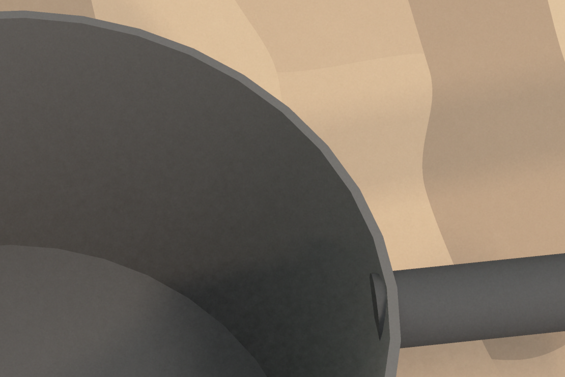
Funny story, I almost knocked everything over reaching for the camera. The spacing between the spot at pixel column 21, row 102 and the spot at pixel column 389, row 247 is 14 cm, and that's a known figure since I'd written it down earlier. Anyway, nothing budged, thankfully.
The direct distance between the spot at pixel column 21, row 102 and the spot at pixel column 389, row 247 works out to 14 cm.
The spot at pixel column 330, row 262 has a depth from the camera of 48.4 cm.
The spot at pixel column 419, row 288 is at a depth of 44.6 cm.
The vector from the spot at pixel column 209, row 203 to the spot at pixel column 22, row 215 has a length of 6.3 cm.
